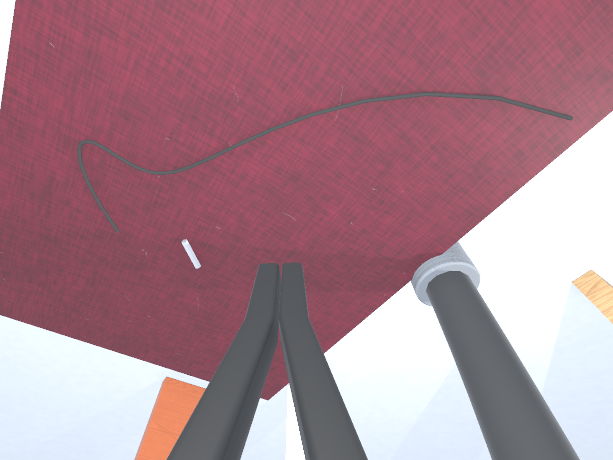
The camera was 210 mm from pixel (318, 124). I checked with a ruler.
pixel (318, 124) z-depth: 210 mm
